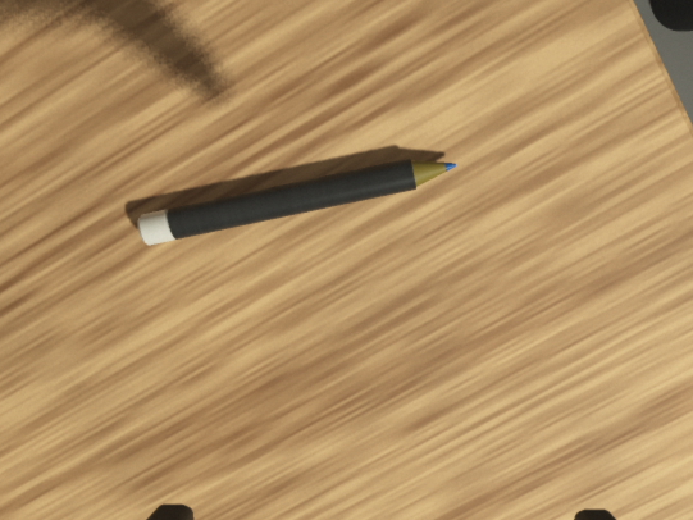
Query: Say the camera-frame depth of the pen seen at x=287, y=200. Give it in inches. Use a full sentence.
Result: Along the camera's viewing axis, the pen seen at x=287, y=200 is 8.3 inches out.
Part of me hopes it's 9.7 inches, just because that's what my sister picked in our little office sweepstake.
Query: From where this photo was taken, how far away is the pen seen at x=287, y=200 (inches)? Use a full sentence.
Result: The camera is separated from the pen seen at x=287, y=200 by 8.3 inches.
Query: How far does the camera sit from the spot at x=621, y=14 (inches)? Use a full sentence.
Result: The distance from the camera to the spot at x=621, y=14 is 8 inches.
